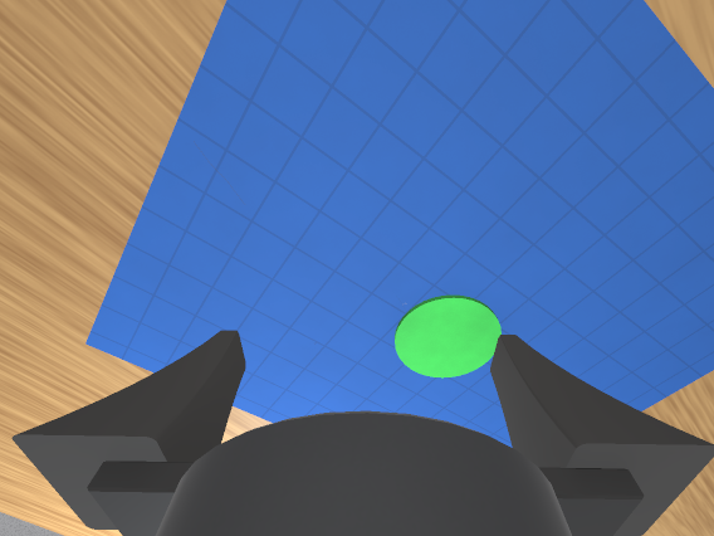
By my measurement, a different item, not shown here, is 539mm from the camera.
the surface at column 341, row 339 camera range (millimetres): 306
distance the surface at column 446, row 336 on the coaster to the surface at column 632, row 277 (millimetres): 146
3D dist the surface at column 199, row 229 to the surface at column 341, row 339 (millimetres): 139
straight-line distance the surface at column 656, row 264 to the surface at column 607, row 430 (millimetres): 254
